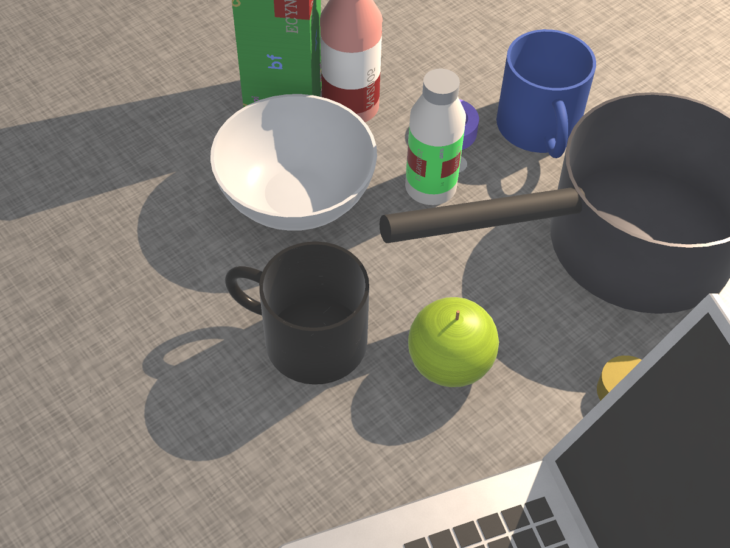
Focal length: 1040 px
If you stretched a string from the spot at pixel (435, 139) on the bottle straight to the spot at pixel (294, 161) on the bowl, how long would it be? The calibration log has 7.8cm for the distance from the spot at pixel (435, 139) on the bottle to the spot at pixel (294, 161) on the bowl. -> 7.8cm.
